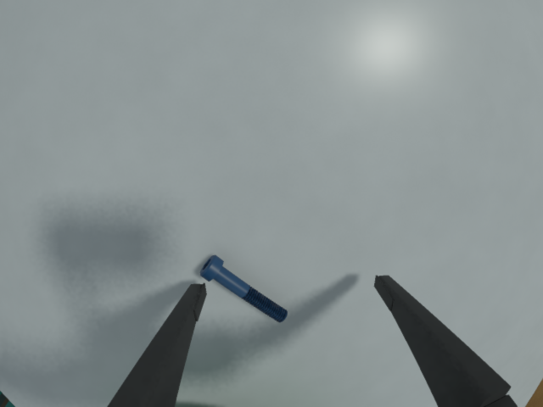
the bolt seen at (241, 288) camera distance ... 0.12m.
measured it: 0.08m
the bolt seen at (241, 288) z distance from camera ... 0.08m.
